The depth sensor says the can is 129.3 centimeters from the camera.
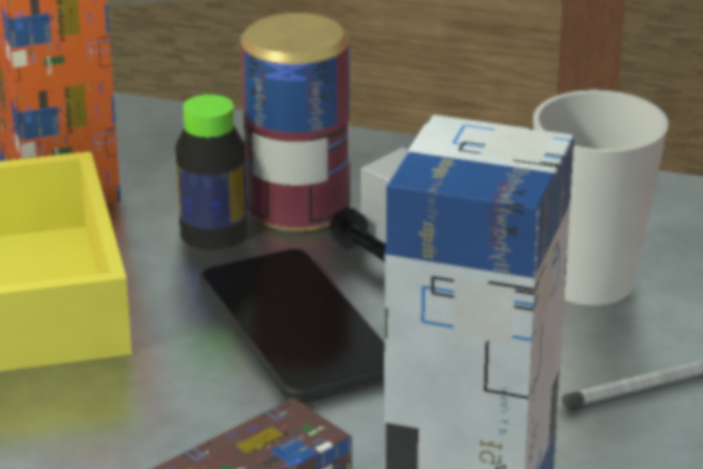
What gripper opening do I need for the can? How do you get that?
Distance = 129.3 cm (given)
Edges: (244, 122), (349, 122)
Size in pixels = 349 - 244 = 105 px
Focal length ≈ 2120 px
Physical size = distance × size in pixels / focal length = 129.3 × 105 / 2120 = 6.4 cm
